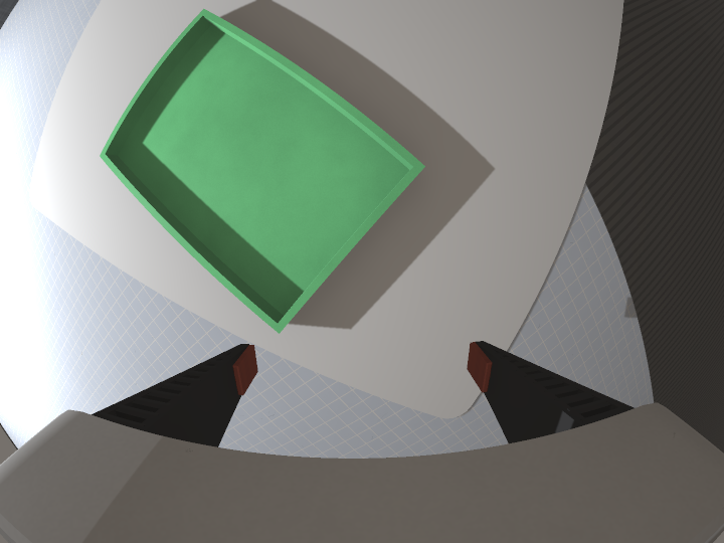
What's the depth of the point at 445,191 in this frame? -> 18.2 cm, roughly.
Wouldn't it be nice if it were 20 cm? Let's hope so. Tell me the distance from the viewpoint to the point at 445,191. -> Maybe 18.2 cm.
